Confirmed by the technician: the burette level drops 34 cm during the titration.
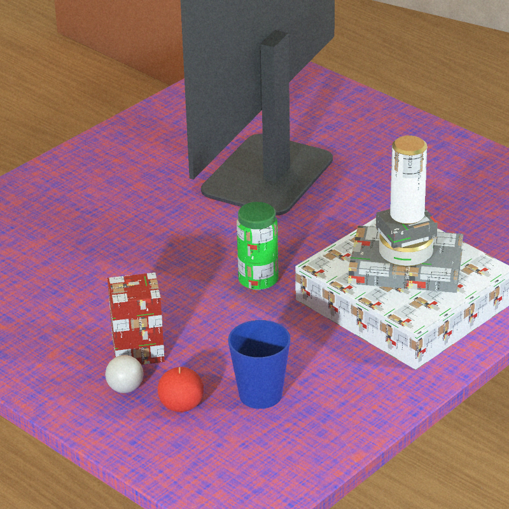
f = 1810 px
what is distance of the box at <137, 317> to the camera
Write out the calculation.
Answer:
Physical size ≈ 7.5 cm
Endpoints: (110, 321), (161, 317)
Apparent size = √((161 - 110)² + (321 - 317)²) = 51 px
Distance = focal length · physical size / apparent size = 1810 · 7.5 / 51 = 266.2 cm
